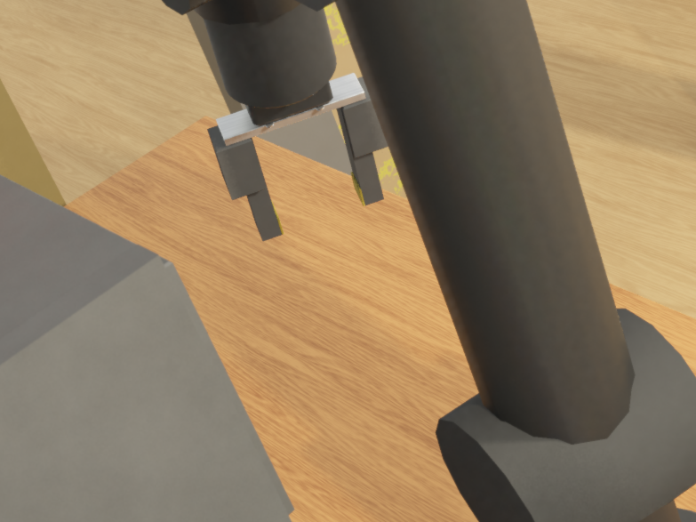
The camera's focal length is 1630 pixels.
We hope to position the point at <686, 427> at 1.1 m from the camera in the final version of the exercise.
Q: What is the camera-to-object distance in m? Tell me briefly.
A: The point at <686, 427> sits 0.868 m from the camera.
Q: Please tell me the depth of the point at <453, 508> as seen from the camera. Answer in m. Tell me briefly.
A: The point at <453, 508> has a depth from the camera of 1.133 m.
